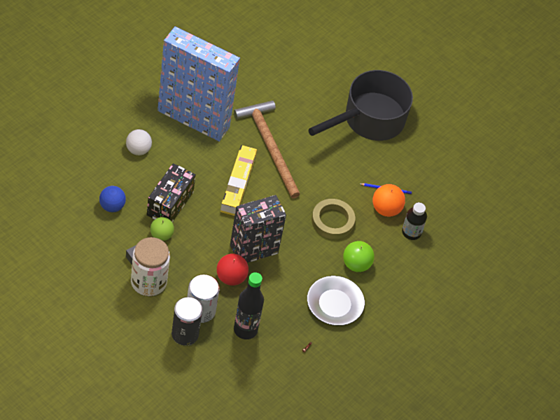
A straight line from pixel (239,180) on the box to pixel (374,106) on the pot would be 0.48 metres long.
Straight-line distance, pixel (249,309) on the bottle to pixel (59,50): 1.02 metres.
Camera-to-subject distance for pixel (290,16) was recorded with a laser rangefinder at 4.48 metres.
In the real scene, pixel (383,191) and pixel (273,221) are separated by 0.34 metres, point to point.
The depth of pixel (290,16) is 4.48 metres.
